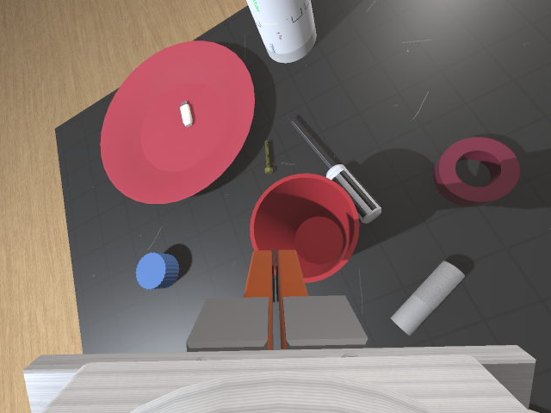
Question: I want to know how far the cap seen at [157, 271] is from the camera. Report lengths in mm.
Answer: Around 287 millimeters

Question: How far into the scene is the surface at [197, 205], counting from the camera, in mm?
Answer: Around 319 millimeters

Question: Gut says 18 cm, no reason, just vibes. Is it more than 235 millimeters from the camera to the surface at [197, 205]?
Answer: Yes

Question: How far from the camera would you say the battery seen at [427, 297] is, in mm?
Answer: Around 218 millimeters

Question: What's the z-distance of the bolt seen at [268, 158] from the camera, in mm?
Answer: Around 300 millimeters

